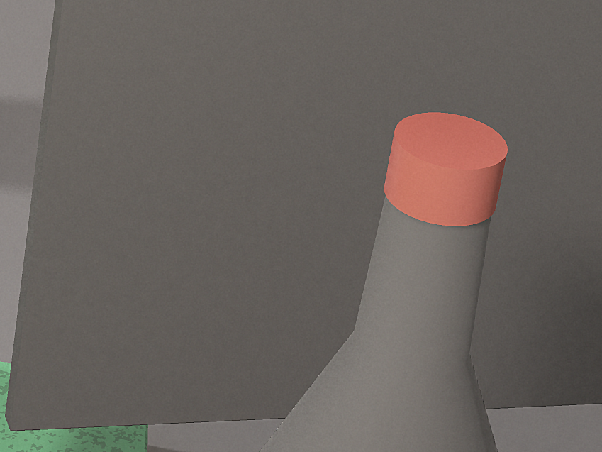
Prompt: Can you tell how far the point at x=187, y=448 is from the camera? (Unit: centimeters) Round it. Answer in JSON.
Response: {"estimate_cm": 122}

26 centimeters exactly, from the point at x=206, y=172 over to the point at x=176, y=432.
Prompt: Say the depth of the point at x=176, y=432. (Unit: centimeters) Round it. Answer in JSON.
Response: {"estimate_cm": 122}

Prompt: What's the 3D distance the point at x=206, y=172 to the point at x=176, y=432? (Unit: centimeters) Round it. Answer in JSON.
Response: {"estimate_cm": 26}

